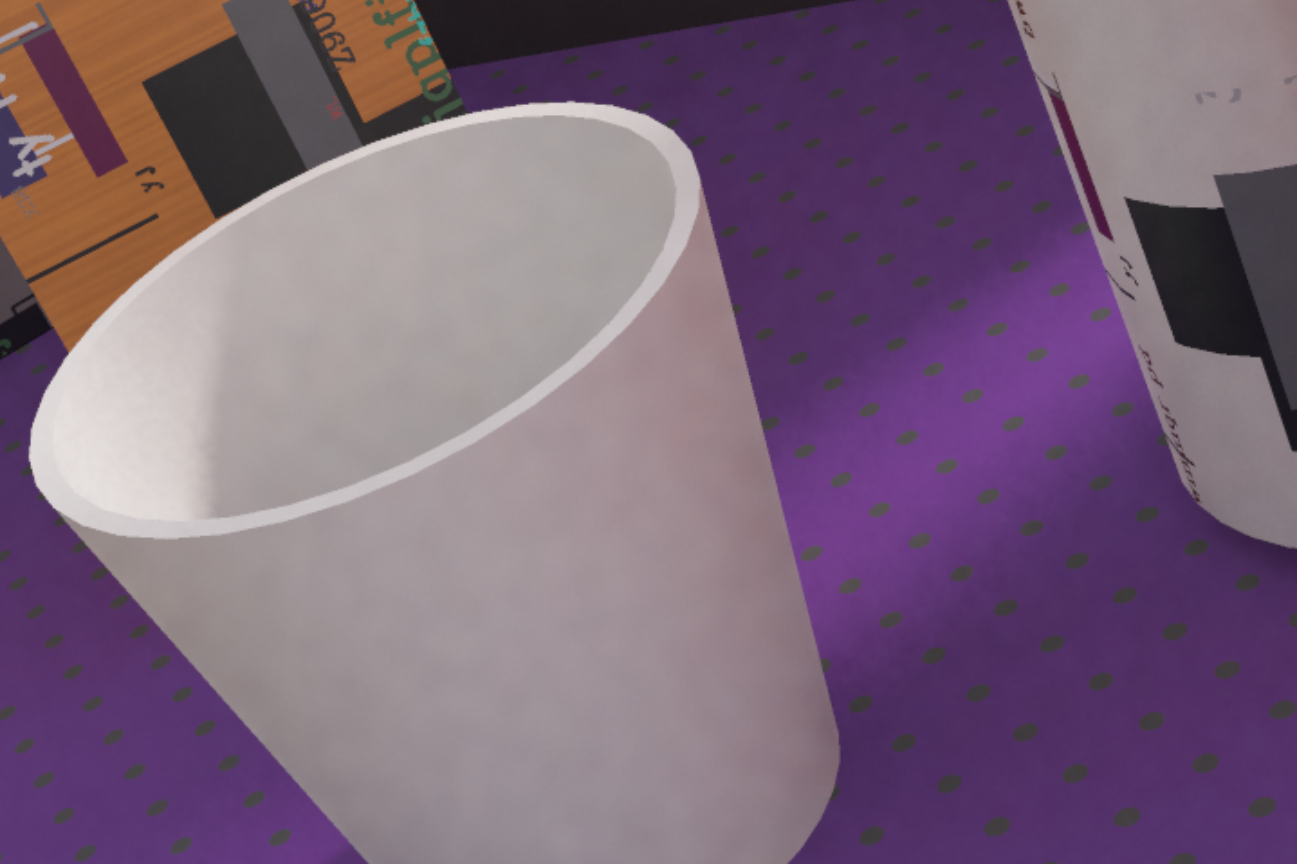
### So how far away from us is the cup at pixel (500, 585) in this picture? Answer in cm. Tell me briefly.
The cup at pixel (500, 585) is at a depth of 34 cm.

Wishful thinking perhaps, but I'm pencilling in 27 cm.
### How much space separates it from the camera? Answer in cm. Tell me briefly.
Along the camera's viewing axis, the cup at pixel (500, 585) is 34 cm out.

